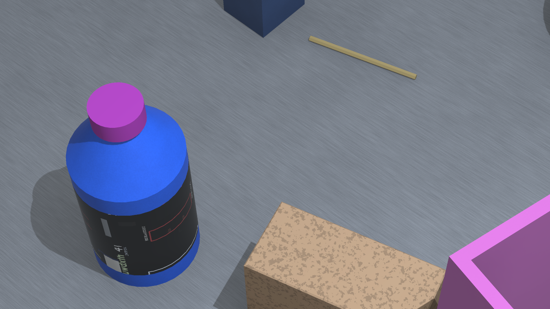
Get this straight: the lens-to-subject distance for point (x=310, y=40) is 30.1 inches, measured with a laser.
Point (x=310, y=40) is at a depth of 30.1 inches.
